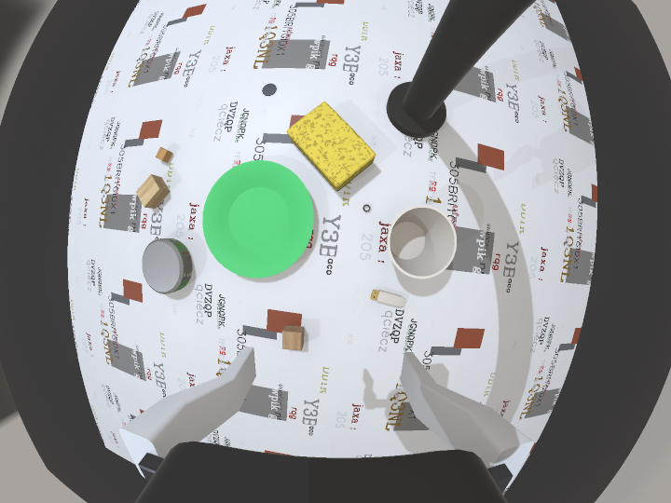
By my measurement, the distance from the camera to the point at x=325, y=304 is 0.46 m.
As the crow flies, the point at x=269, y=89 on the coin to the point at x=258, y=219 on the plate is 0.249 m.
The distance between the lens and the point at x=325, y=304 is 0.46 m.
